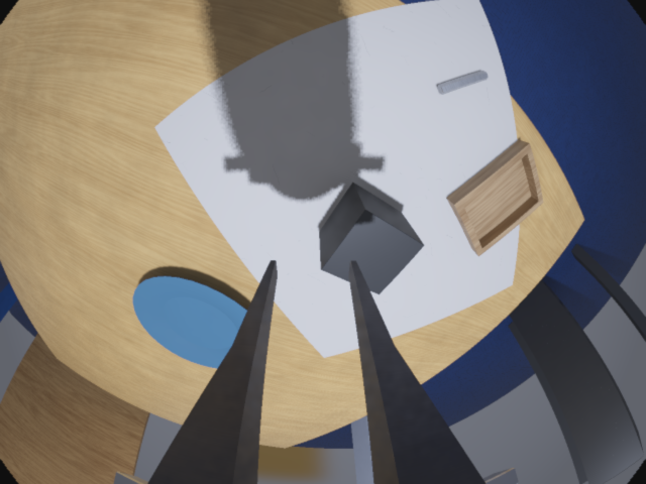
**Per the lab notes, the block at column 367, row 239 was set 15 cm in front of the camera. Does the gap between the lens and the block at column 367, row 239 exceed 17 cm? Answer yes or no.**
no

